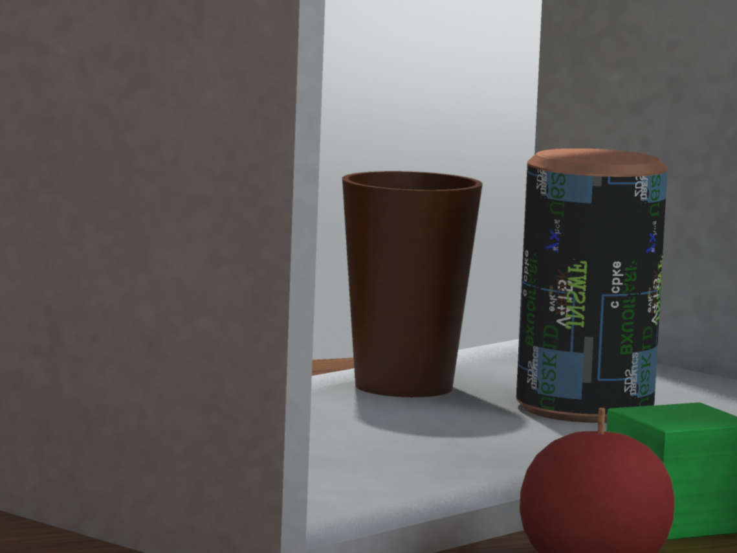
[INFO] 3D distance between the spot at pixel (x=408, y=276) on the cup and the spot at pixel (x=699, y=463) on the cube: 0.2 metres
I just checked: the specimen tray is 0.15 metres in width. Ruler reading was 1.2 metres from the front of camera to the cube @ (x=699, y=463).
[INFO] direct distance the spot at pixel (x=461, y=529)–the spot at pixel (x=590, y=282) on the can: 0.2 metres
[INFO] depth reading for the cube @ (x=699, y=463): 1.2 metres
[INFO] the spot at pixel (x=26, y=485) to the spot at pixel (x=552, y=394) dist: 0.3 metres
